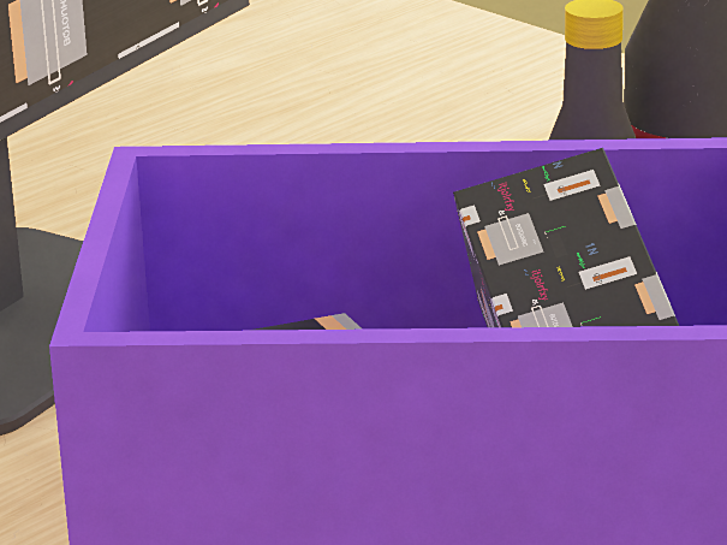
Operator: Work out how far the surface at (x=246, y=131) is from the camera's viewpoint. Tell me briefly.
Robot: Roughly 172.7 centimetres from the viewpoint.
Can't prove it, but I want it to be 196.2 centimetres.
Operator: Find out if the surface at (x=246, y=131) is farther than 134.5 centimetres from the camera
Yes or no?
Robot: Yes.
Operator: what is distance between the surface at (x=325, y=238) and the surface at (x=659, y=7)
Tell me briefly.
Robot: roughly 26.3 centimetres
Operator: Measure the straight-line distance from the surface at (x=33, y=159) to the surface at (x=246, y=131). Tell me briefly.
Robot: Roughly 15.2 centimetres in a straight line.
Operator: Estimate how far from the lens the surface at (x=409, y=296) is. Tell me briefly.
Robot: Approximately 116.3 centimetres.
